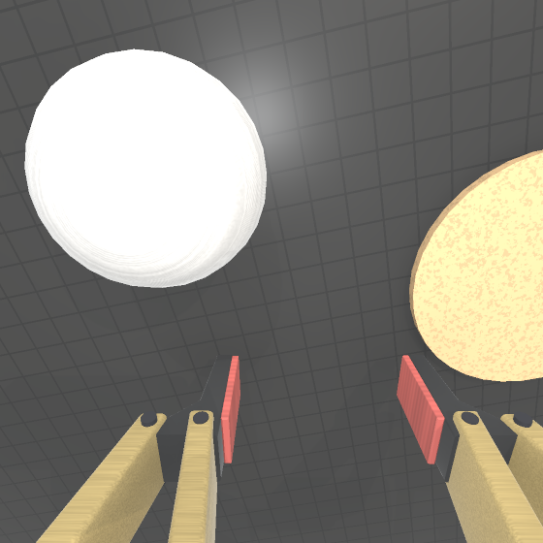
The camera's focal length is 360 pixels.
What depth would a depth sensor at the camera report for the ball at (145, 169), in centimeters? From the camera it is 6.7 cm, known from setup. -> 6.7
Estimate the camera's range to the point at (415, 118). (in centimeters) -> 11.6
